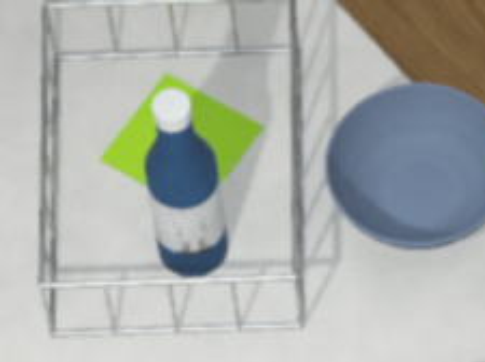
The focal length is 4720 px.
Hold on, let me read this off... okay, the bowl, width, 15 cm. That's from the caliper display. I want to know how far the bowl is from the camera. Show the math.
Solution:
True size ≈ 15.0 cm (from the question)
Edge pixels: (355, 228), (480, 103)
Size in pixels = √((480 - 355)² + (228 - 103)²) = 177 px
Distance from the camera = focal length · true size / size in pixels = 4720 · 15.0 / 177 = 400.0 cm
